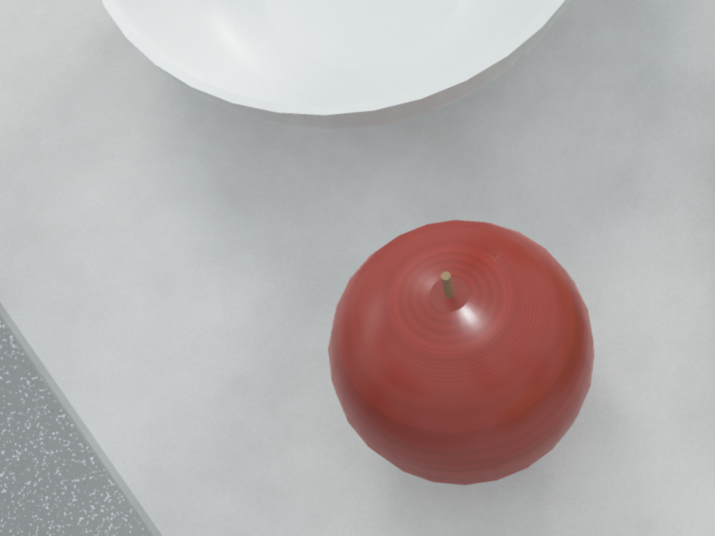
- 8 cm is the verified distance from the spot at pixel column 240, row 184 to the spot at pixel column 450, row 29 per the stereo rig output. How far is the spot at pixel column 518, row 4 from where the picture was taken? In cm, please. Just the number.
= 63.6
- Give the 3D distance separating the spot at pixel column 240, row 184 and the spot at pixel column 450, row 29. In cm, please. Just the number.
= 8
